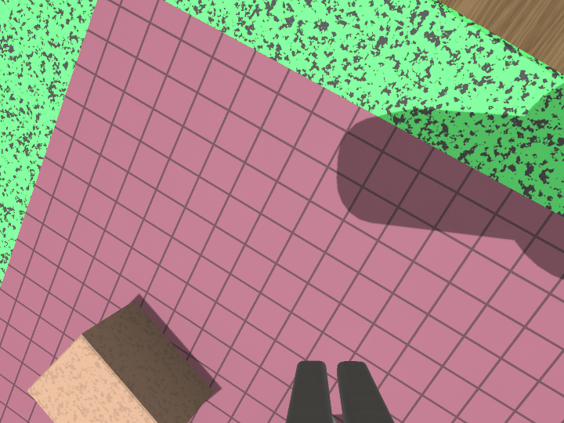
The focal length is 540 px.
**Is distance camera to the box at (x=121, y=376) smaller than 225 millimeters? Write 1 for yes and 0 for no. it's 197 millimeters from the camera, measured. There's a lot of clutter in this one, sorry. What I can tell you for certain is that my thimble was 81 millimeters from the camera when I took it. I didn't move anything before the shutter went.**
1

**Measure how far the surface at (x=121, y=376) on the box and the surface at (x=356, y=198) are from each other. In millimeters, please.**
108 millimeters

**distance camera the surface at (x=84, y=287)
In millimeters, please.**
237 millimeters

